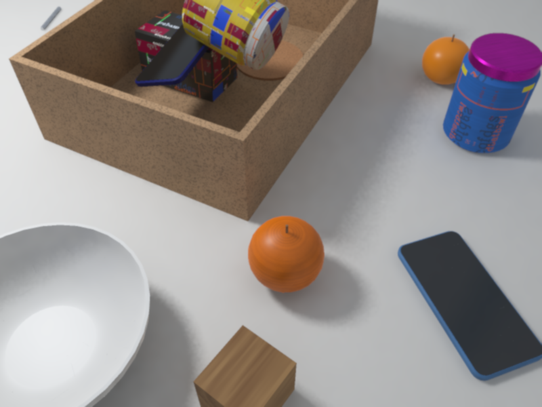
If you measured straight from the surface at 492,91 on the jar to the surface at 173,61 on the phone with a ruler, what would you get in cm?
37 cm
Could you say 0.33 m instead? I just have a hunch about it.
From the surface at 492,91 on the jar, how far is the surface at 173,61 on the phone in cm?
37 cm
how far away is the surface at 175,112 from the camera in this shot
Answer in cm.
51.7 cm
